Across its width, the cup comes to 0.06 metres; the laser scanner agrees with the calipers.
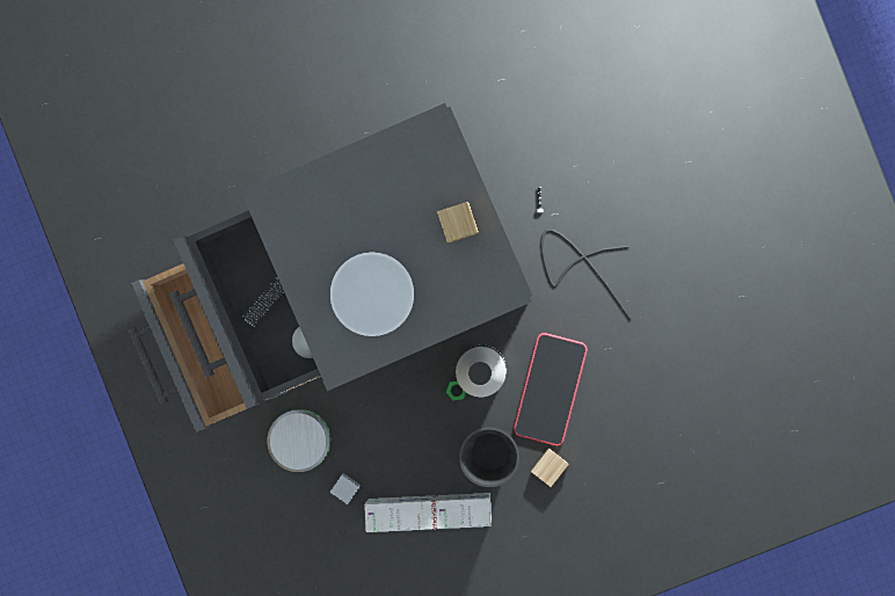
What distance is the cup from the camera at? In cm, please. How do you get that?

Physical size = 6.0 cm (from the question)
Opposite edges: (459, 457), (518, 457)
Size in pixels = 518 - 459 = 59 px
Focal length ≈ 2270 px
Distance = focal length × physical size / size in pixels = 2270 × 6.0 / 59 = 230.8 cm
